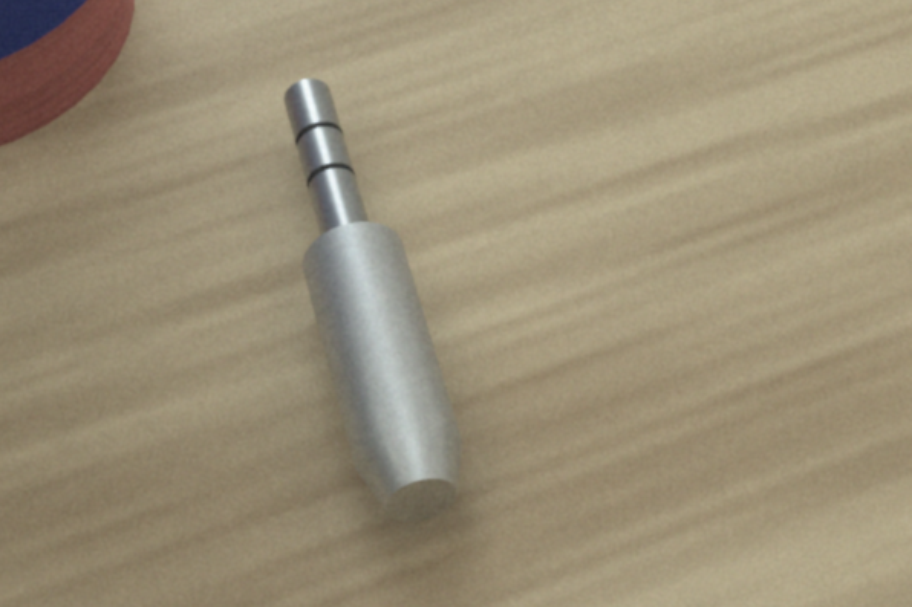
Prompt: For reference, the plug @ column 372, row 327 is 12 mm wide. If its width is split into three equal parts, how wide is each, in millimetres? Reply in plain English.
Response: It works out to 4 mm.

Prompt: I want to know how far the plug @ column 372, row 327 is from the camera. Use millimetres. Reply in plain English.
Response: That's 258 mm.

